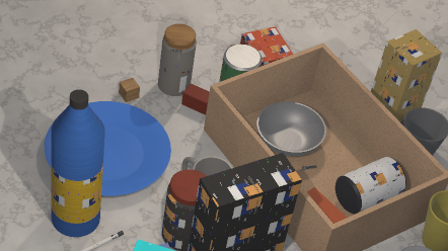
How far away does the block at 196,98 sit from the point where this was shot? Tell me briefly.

2.1 m or so.

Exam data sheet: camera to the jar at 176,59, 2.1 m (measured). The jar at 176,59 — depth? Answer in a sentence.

That's given as 2.1 m.

